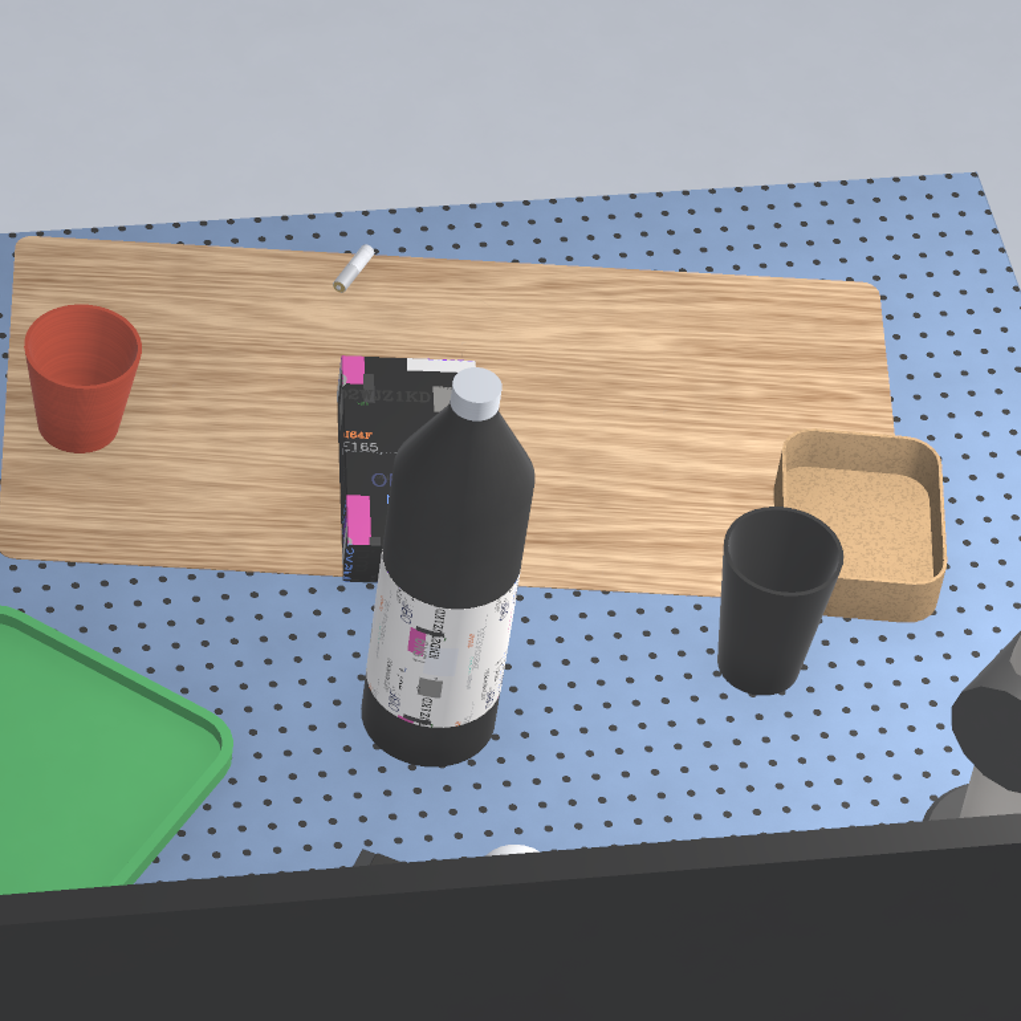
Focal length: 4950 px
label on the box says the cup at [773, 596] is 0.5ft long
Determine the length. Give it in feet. 0.5
